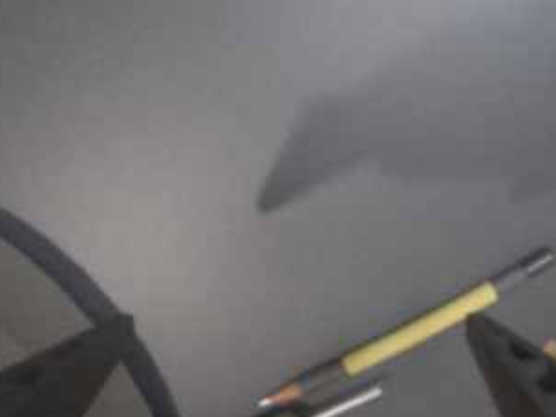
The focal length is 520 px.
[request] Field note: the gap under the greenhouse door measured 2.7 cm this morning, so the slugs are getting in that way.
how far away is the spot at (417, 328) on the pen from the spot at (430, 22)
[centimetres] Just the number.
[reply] 13
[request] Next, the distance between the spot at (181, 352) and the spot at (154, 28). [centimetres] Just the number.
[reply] 14.7
